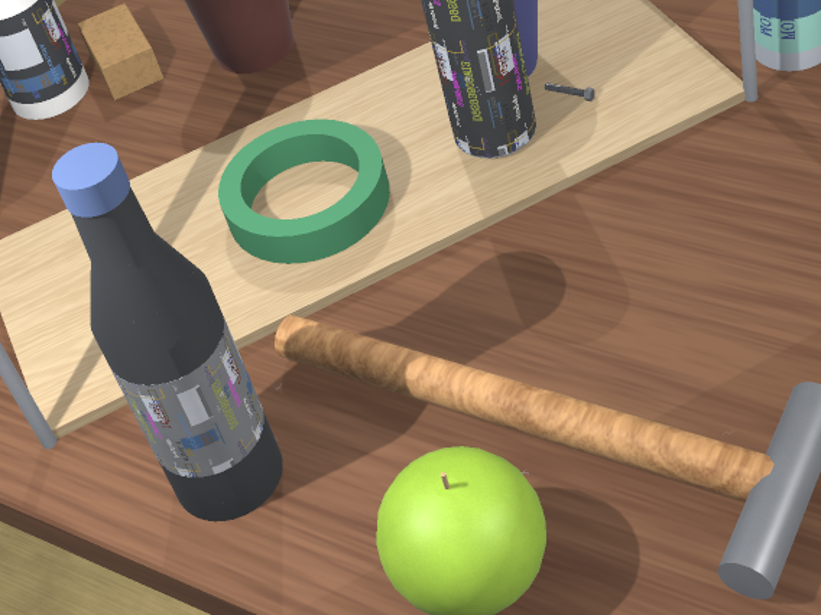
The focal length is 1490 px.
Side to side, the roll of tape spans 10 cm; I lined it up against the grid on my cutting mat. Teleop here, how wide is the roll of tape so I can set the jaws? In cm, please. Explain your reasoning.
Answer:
True size = 10.0 cm (from the question)
No estimate is needed, so the answer is 10.0 cm.
